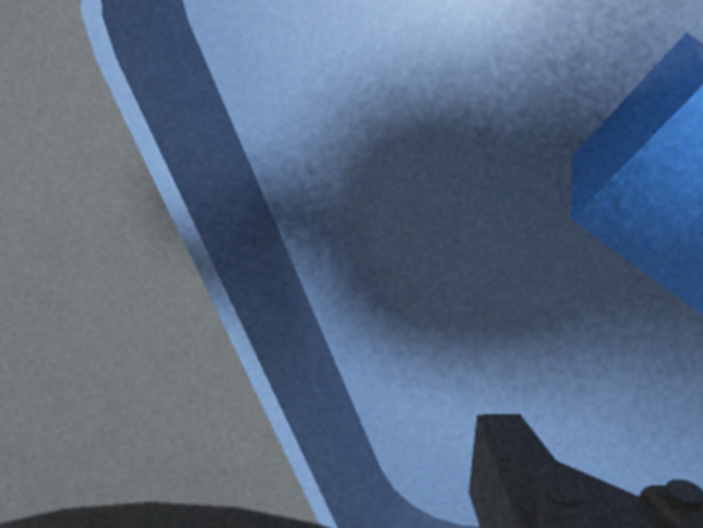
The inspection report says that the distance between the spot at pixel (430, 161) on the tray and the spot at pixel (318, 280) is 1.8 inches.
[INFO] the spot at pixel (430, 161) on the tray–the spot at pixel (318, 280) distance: 1.8 inches
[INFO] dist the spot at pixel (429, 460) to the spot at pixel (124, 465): 4.2 inches
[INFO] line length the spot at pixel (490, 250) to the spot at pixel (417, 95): 1.7 inches
